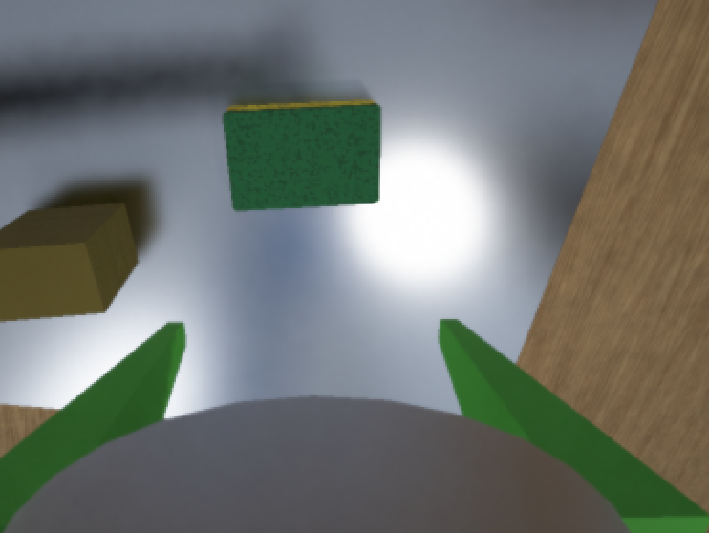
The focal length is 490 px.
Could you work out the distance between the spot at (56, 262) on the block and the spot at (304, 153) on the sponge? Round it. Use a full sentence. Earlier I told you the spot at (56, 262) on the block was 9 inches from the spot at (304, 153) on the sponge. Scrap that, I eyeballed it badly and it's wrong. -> A string stretched from the spot at (56, 262) on the block to the spot at (304, 153) on the sponge would measure 7 inches.
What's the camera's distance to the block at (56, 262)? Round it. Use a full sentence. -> The distance between the lens and the block at (56, 262) is 12 inches.
